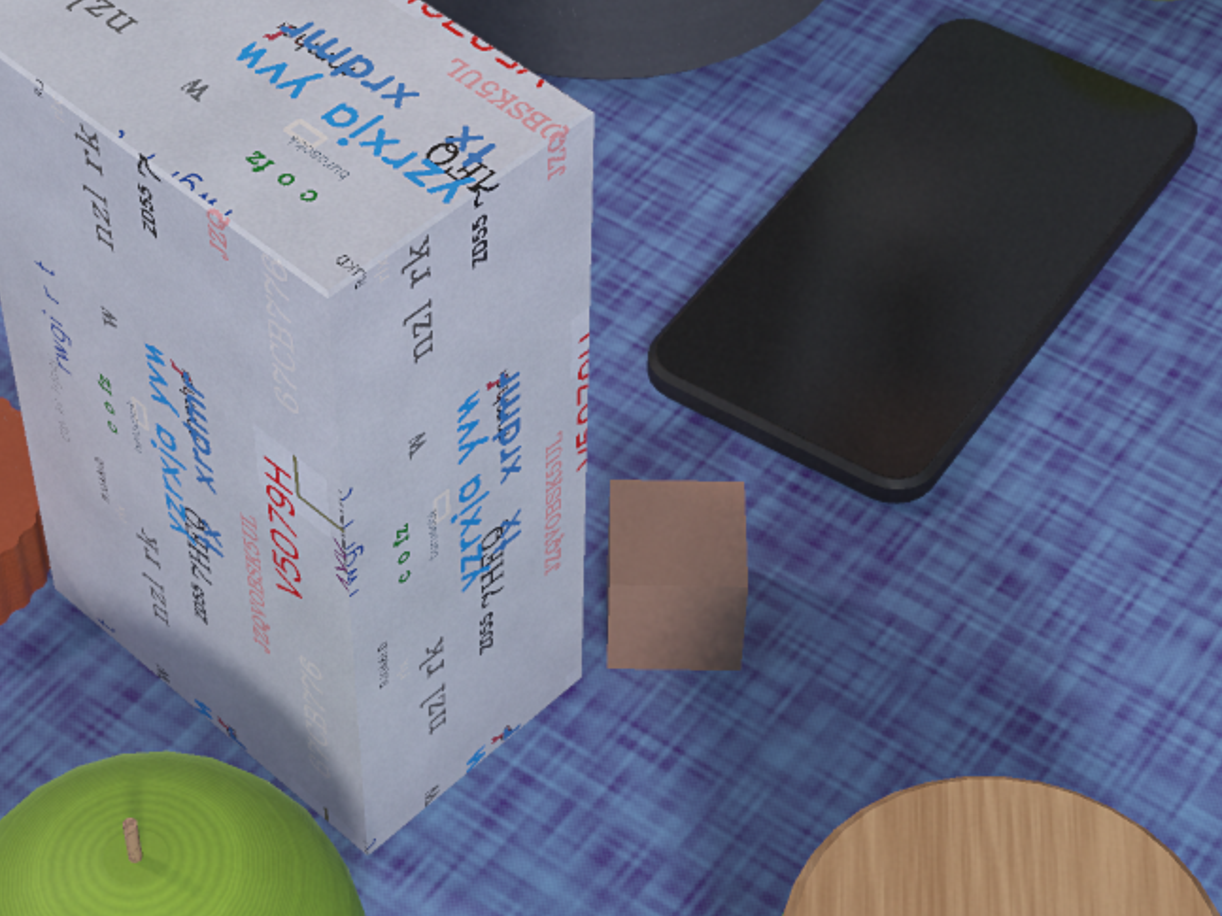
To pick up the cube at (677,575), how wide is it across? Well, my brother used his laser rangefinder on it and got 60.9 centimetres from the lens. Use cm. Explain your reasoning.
Distance from the camera ≈ 60.9 cm (from the question)
Endpoints: (609, 573), (747, 576)
Span in the image = sqrt((747 - 609)^2 + (576 - 573)^2) = 138 px
Focal length ≈ 2910 px
Physical span = distance from the camera * span in the image / focal length = 60.9 * 138 / 2910 = 2.9 cm
